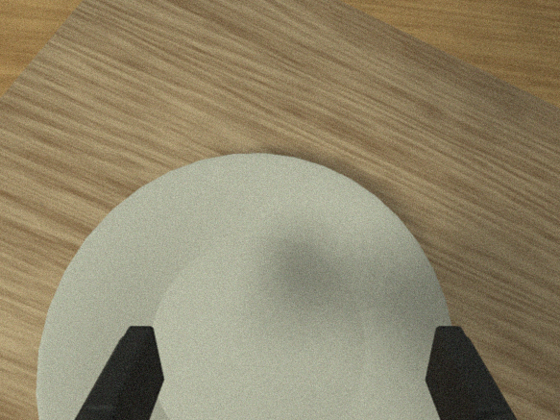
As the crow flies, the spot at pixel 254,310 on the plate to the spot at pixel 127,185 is 10 centimeters.
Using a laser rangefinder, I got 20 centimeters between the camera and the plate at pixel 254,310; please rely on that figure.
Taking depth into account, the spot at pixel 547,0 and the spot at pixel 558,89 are 9 centimeters apart.
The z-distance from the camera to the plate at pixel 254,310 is 20 centimeters.
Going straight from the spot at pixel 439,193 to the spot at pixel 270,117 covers 12 centimeters.
